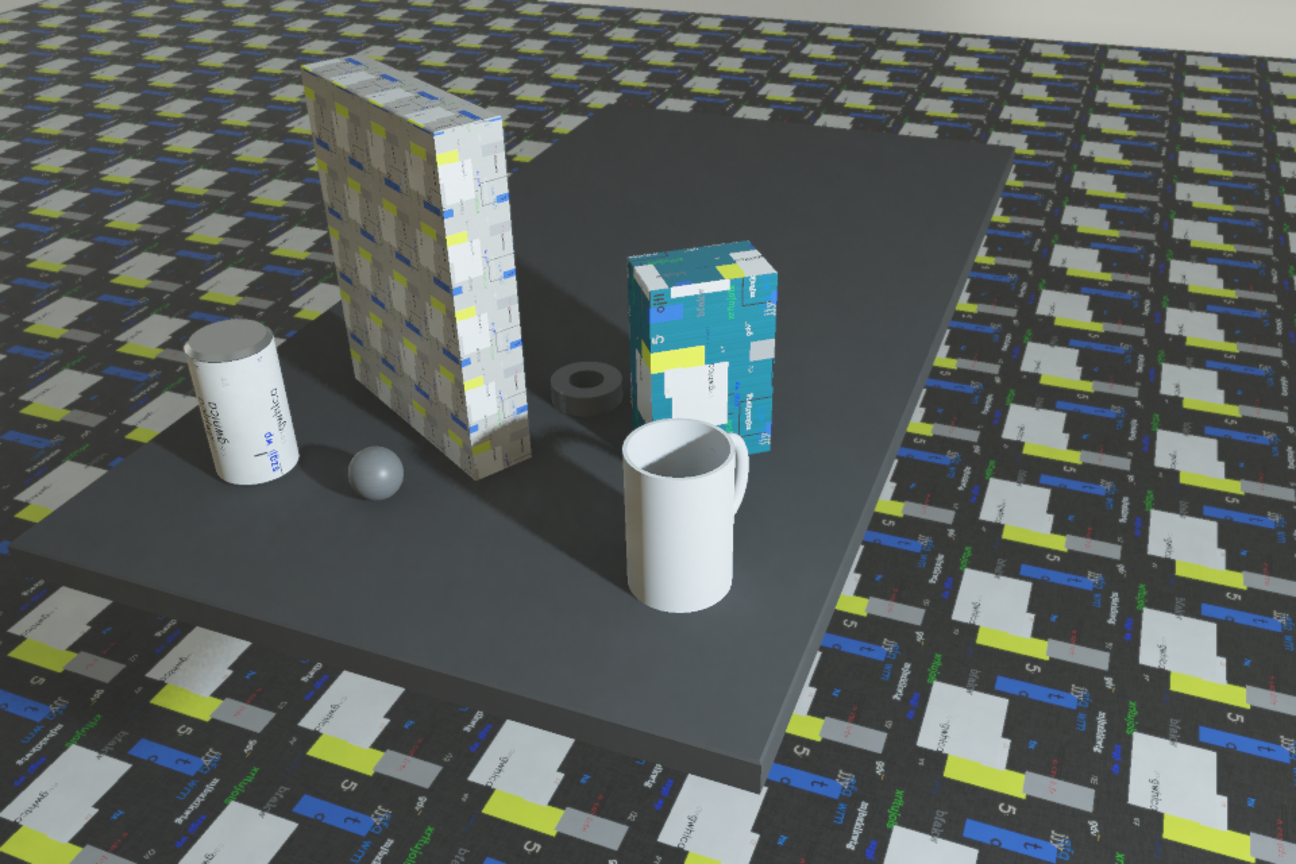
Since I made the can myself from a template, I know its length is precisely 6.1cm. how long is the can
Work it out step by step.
Real size ≈ 6.1 cm (given)
There's nothing to calculate: the length is 6.1 cm.
